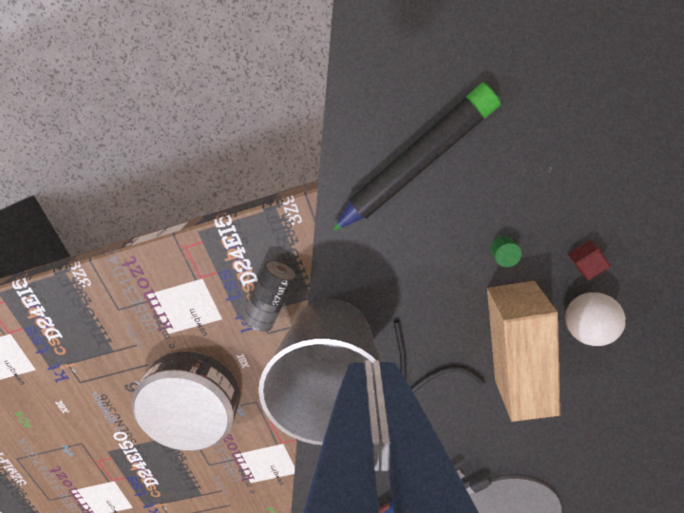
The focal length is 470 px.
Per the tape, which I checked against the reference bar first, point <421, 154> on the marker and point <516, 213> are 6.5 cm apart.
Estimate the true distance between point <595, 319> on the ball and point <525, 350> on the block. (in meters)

About 0.04 metres

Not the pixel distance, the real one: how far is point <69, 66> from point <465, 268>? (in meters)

About 0.736 metres

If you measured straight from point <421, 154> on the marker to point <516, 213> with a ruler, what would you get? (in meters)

0.065 metres

